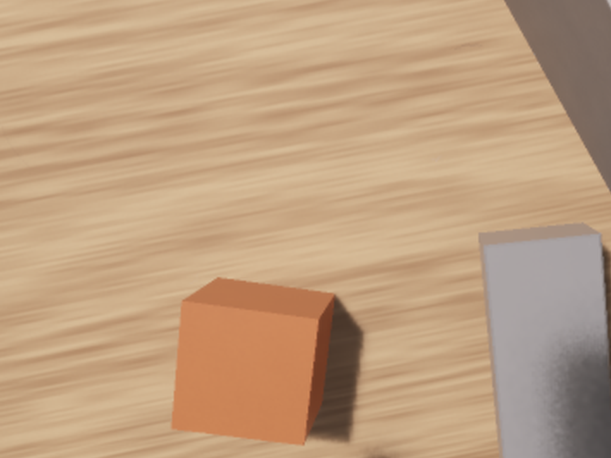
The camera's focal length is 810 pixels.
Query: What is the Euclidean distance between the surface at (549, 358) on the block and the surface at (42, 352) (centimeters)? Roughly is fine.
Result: 12 cm
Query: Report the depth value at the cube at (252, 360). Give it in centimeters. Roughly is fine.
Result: 17 cm
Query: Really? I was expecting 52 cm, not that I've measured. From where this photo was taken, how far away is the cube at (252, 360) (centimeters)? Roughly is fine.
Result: 17 cm
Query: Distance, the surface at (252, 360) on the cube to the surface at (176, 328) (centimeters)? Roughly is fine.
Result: 4 cm
